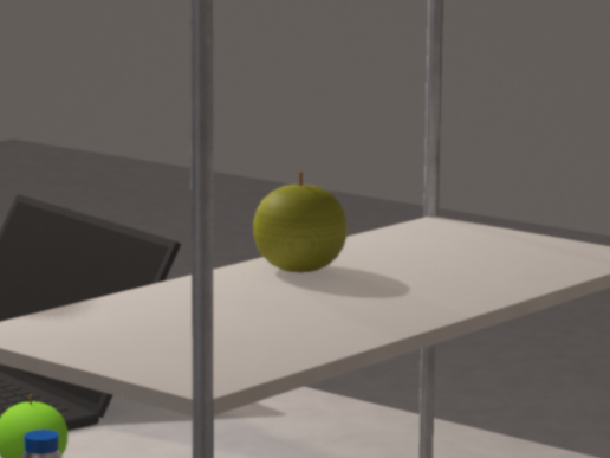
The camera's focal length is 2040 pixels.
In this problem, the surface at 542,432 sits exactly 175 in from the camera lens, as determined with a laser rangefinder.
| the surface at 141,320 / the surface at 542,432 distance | 126 in. |
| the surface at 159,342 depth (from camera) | 51 in. |
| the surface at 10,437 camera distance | 78 in. |
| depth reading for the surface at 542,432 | 175 in. |
